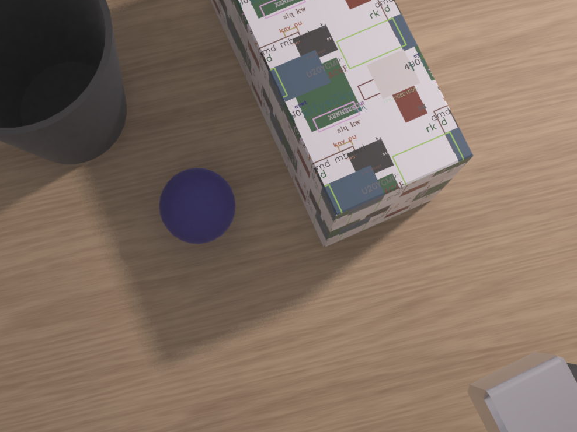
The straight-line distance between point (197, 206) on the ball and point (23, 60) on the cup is 5.1 inches.
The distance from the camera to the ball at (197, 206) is 16.3 inches.
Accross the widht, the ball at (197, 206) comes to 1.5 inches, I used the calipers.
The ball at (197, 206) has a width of 1.5 inches.
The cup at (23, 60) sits 17.5 inches from the camera.
